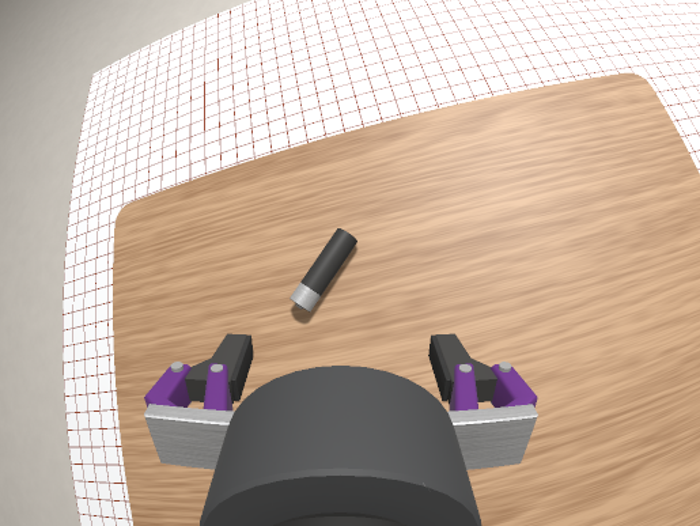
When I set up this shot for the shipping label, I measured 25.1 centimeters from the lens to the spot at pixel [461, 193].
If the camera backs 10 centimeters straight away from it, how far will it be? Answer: 35.1 centimeters.
